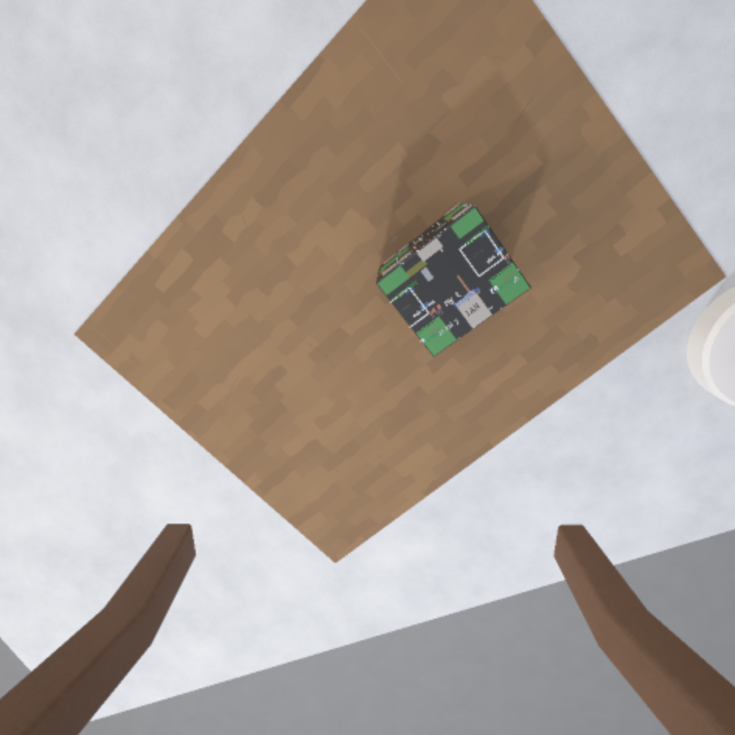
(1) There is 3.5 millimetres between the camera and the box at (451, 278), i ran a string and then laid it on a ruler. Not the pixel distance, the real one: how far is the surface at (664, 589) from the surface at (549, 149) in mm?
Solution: 1479 millimetres
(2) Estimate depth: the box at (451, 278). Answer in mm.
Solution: That 3.5 millimetres doesn't fit this picture. I'd estimate 280 millimetres.
